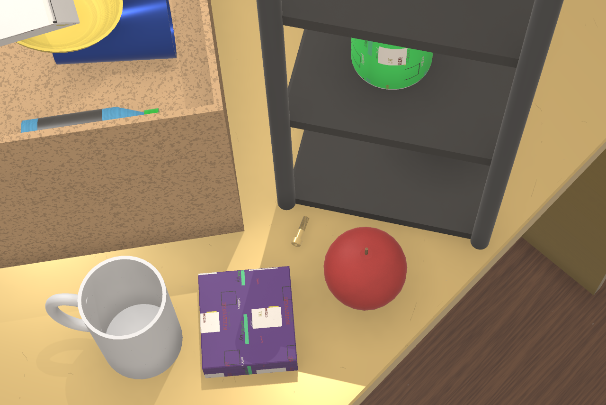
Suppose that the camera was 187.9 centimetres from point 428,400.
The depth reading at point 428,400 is 187.9 centimetres.
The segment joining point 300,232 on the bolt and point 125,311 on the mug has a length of 17 centimetres.
